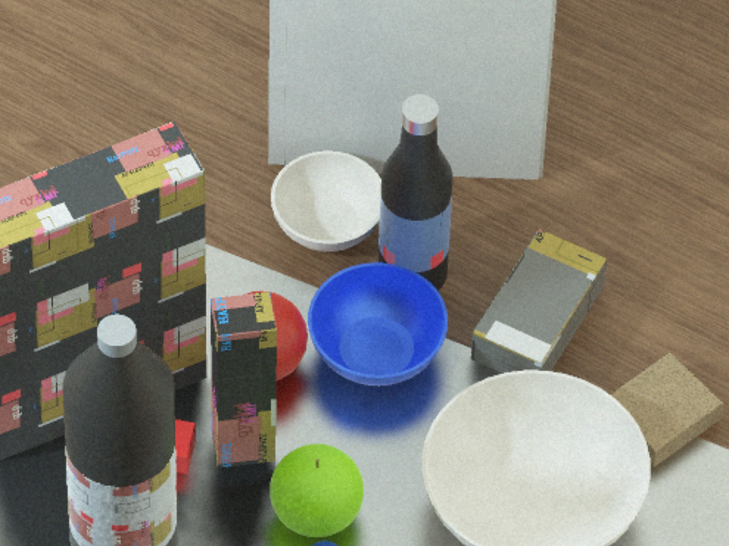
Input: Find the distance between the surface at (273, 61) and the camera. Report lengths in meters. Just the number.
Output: 4.35
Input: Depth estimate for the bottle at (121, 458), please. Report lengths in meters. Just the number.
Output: 4.06
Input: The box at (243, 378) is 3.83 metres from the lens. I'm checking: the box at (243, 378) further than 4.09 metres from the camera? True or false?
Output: false
